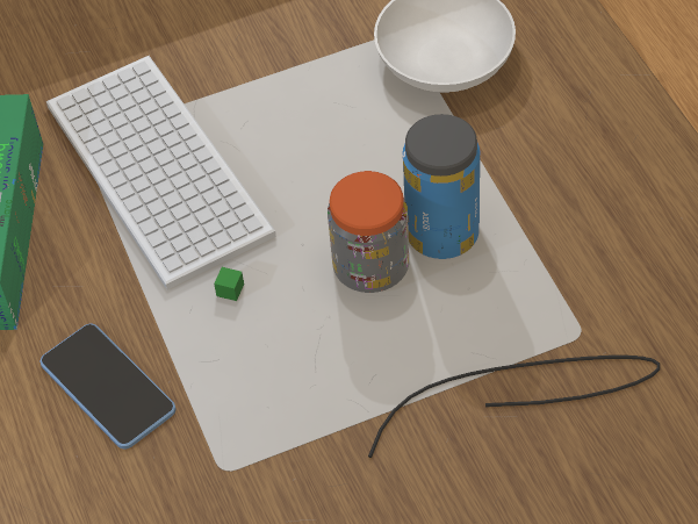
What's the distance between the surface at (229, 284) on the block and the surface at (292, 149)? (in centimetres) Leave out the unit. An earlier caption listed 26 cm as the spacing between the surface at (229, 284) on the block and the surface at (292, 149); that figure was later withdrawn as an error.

21

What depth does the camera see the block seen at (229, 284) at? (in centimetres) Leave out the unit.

178

